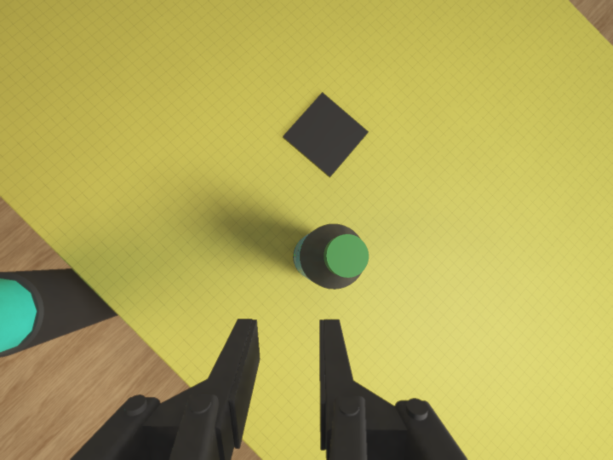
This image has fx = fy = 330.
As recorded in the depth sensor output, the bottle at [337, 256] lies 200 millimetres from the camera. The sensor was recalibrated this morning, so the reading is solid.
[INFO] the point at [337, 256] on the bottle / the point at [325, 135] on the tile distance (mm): 203
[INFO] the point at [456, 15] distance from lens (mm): 396
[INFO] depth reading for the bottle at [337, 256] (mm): 200
